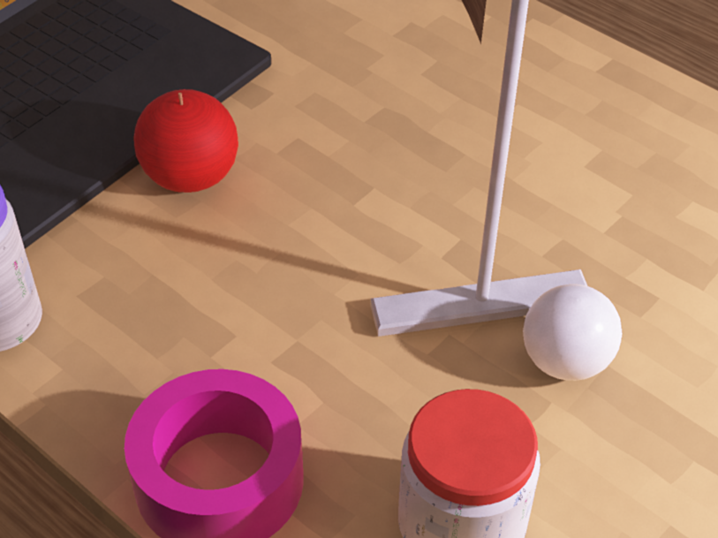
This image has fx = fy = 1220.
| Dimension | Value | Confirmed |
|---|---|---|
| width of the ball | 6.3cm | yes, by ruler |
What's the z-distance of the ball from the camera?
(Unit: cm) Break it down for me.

Real span ≈ 6.3 cm (given)
Opposite edges: (523, 332), (621, 332)
Apparent span = 621 − 523 = 98 px
Distance = focal length × real span / apparent span = 1220 × 6.3 / 98 = 78.4 cm
